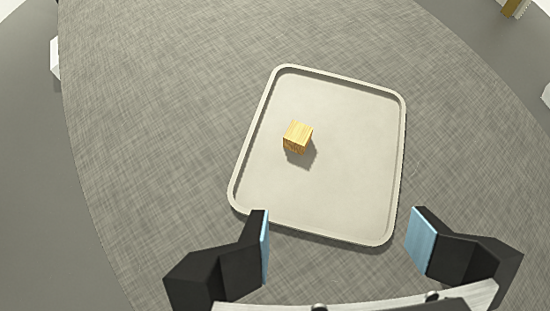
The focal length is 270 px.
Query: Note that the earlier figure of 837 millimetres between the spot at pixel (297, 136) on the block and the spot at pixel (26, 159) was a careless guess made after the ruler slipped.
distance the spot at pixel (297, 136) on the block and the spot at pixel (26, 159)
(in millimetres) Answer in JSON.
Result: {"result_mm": 1912}
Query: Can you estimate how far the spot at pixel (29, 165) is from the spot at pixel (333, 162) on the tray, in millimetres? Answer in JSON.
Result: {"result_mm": 1876}
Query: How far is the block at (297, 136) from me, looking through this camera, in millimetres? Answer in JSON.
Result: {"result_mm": 289}
